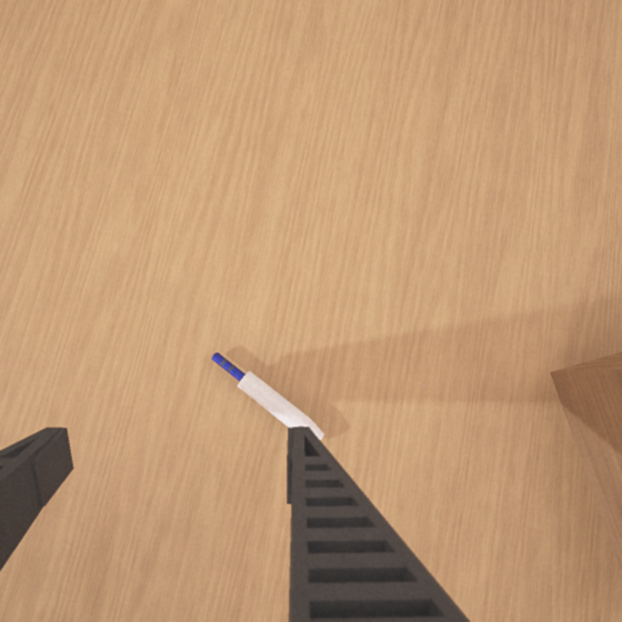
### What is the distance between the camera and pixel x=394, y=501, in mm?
159mm.

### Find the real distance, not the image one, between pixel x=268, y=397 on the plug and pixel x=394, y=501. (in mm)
59mm.

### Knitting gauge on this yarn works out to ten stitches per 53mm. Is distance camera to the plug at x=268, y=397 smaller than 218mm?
Yes.

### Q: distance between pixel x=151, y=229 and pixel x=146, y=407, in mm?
68mm.

